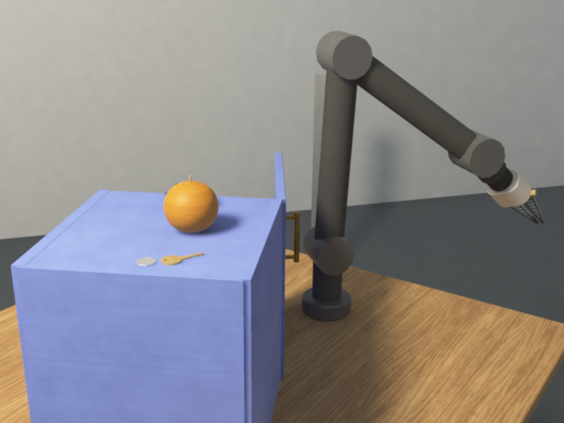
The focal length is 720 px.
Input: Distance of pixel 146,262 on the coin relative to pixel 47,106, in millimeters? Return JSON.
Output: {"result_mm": 3144}
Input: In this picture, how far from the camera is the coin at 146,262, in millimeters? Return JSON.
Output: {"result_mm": 897}
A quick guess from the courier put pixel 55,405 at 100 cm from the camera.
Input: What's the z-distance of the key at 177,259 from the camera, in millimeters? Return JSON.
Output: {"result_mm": 904}
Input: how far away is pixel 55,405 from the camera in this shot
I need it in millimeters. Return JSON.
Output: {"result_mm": 947}
